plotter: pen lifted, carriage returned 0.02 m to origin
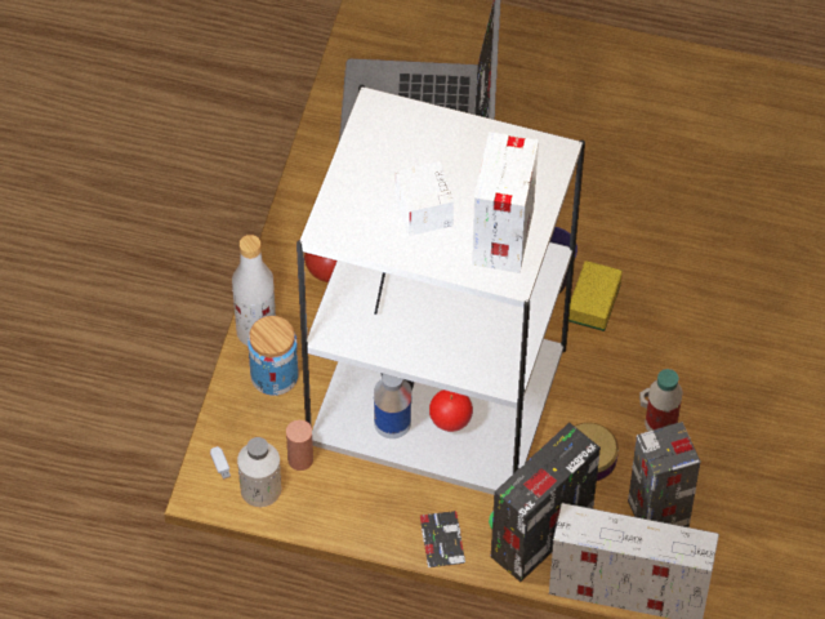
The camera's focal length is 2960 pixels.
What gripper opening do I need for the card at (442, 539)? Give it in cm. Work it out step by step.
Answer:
Depth ≈ 424.8 cm
Edges: (424, 542), (460, 536)
Span in pixels = √((460 − 424)² + (542 − 536)²) = 36 px
Physical span = depth × span in pixels ÷ focal length = 424.8 × 36 ÷ 2960 = 5.2 cm
